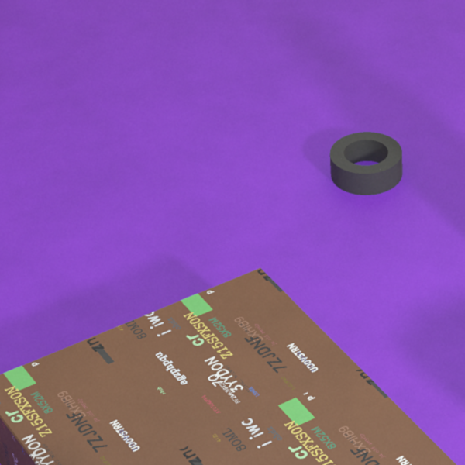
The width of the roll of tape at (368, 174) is 0.05 meters.
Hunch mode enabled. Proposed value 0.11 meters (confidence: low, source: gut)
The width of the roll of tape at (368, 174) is 0.05 meters.
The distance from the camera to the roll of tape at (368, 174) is 1.43 meters.
